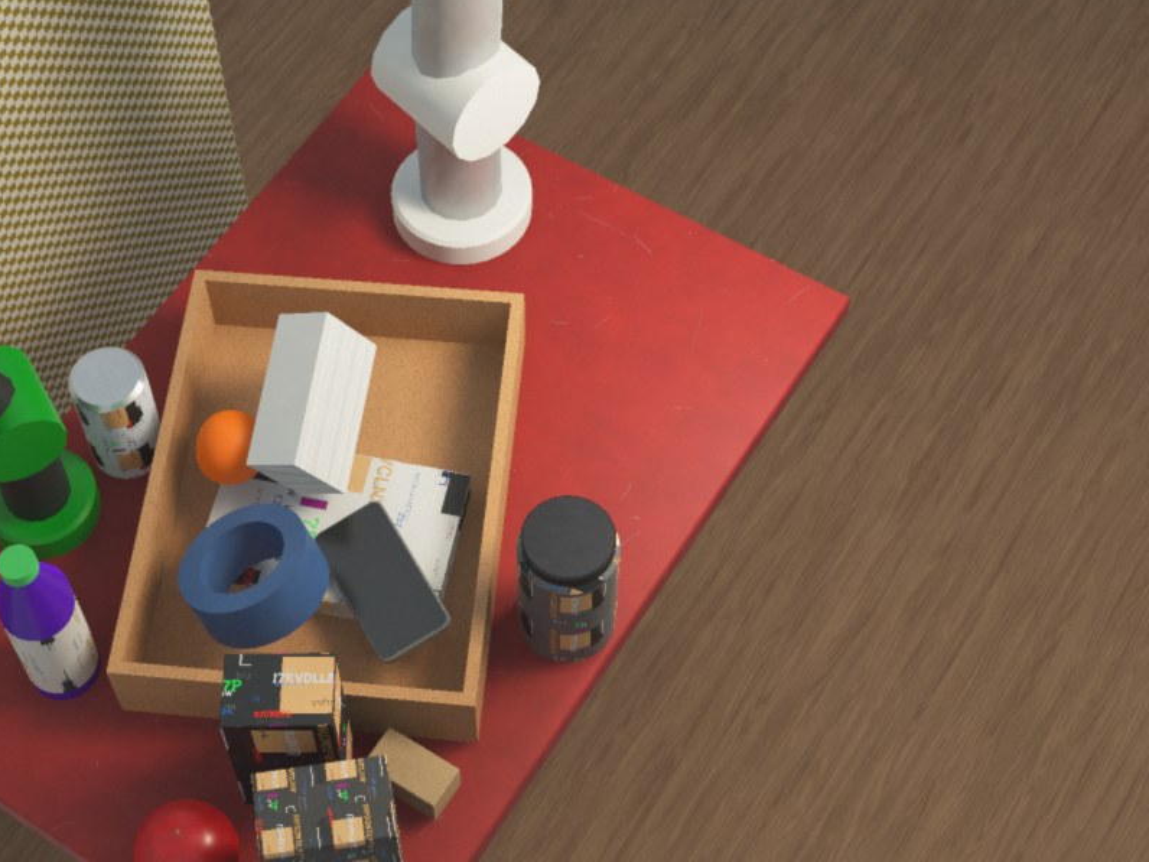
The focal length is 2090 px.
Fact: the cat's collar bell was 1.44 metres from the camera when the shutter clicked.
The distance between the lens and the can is 1.77 metres.
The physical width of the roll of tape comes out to 0.11 metres.
